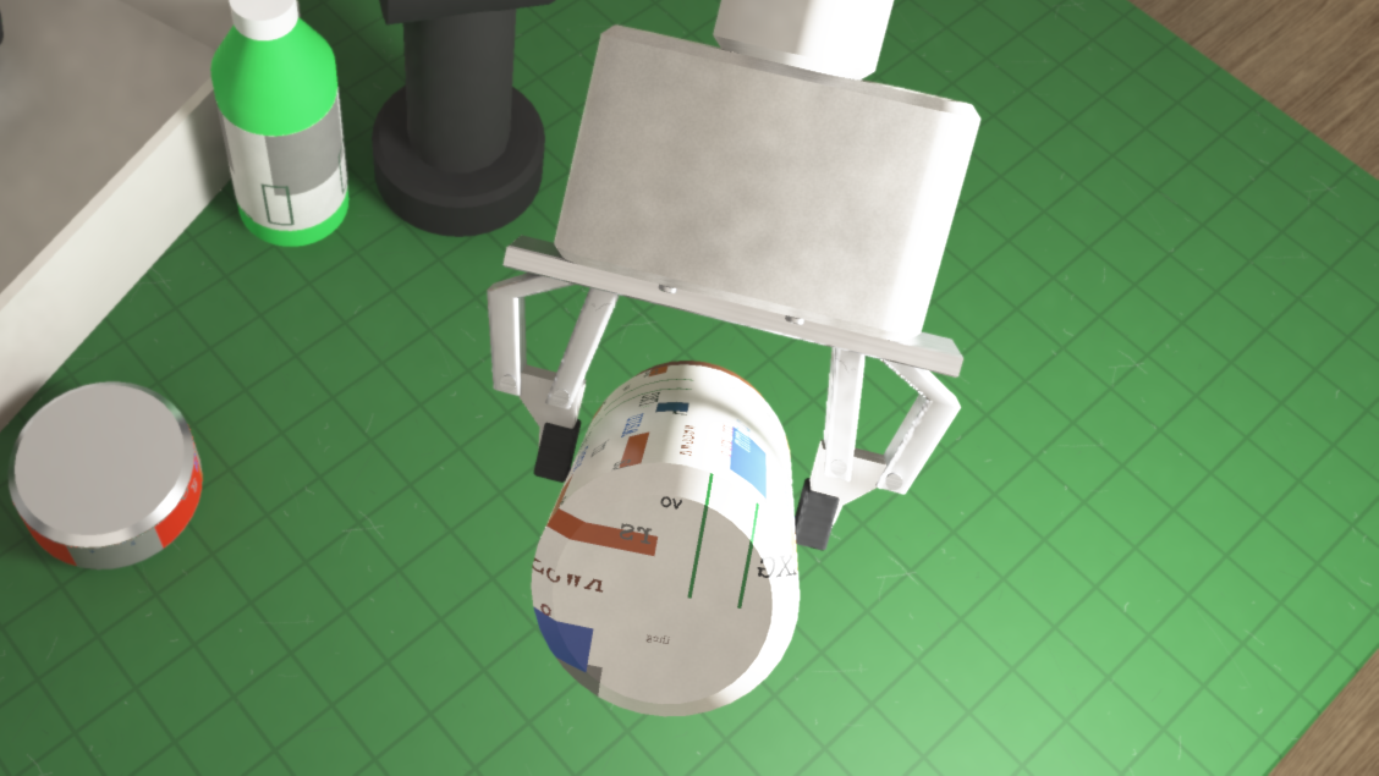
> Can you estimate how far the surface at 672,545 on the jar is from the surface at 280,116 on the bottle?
41.2 cm
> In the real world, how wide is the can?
8.2 cm
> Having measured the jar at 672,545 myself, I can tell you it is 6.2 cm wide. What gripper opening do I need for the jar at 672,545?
6.2 cm
